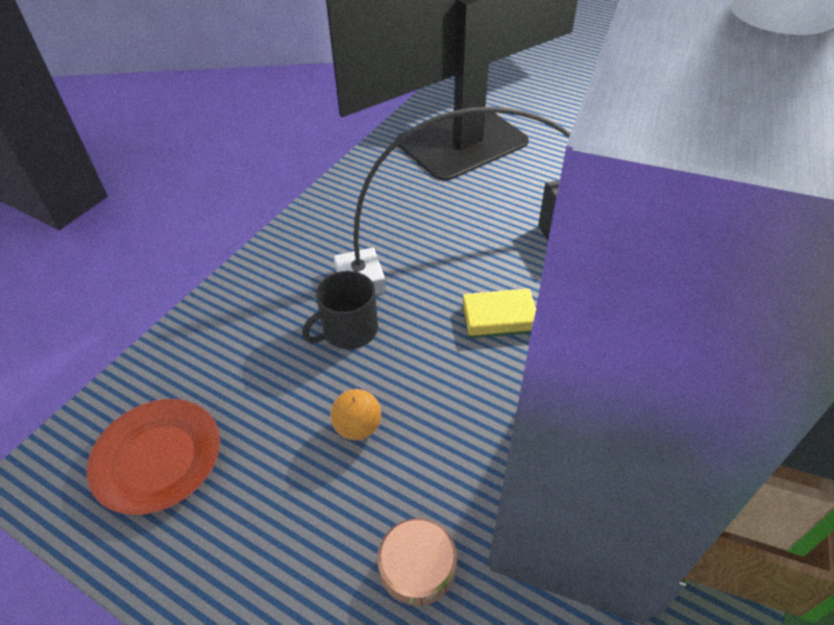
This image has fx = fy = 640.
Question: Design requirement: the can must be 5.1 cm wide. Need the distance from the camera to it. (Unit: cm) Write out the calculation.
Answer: Real span ≈ 8.3 cm
Edges: (377, 561), (456, 561)
Span in pixels = 456 - 377 = 79 px
Distance from the camera = focal length × real span / span in pixels = 640 × 8.3 / 79 = 67.2 cm
